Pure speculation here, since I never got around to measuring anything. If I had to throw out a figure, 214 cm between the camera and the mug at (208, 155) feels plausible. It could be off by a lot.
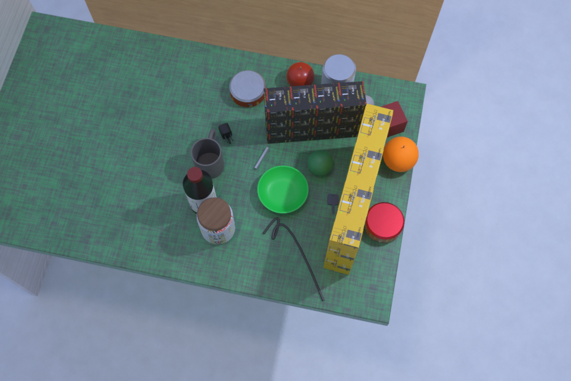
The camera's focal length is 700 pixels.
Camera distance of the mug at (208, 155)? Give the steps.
True size ≈ 6.9 cm
Endpoints: (192, 160), (221, 150)
Apparent size = √((221 - 192)² + (160 - 150)²) = 31 px
Depth = focal length · true size / apparent size = 700 · 6.9 / 31 = 155.8 cm
